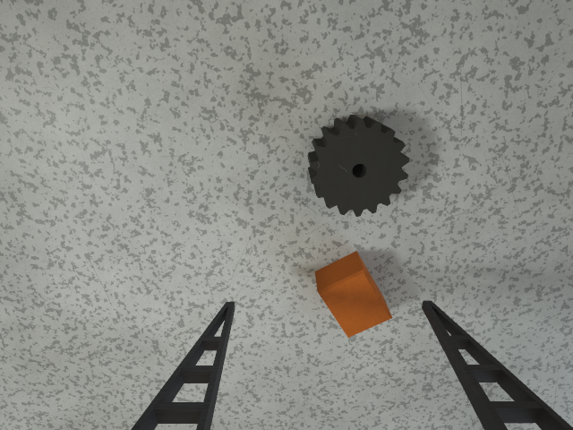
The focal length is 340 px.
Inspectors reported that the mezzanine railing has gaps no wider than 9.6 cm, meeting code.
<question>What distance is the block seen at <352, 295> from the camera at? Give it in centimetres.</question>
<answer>16.4 cm</answer>
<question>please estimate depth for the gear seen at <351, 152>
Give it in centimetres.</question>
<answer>13.8 cm</answer>
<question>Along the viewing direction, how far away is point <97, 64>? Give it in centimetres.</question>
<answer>14.4 cm</answer>
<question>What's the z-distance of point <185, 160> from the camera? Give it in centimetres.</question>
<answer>16 cm</answer>
